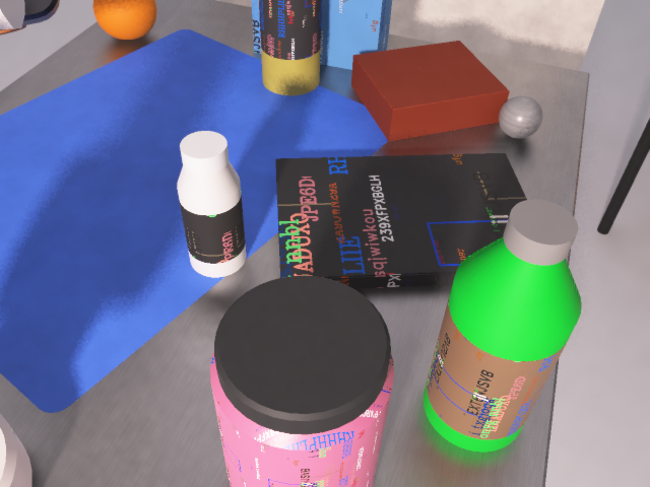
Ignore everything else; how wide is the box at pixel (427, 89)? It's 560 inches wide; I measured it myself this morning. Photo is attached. Roughly 5.3 inches. The 560 inches figure must have the wrong number or unit.
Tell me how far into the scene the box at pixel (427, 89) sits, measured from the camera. 23.1 inches.
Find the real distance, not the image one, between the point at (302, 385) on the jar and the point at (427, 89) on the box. 15.8 inches.
